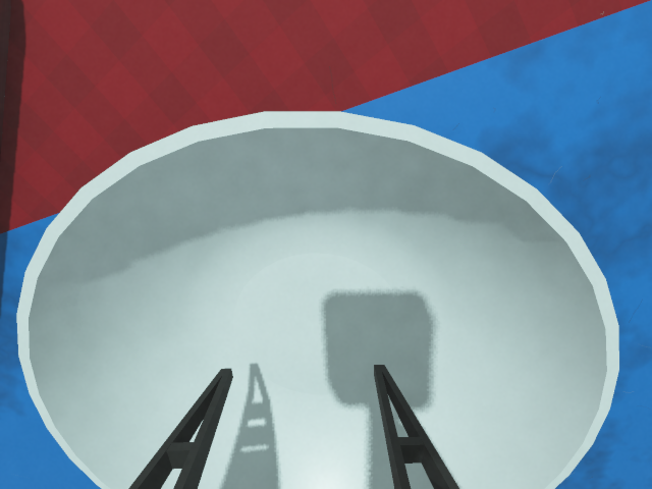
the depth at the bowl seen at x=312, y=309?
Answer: Close to 125mm.
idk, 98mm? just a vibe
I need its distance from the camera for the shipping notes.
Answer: Depth: 125mm.
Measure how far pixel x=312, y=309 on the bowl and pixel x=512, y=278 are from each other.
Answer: 72mm or so.
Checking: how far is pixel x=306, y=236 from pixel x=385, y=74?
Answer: Approximately 59mm.
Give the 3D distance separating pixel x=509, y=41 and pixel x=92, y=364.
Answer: Looks like 169mm.
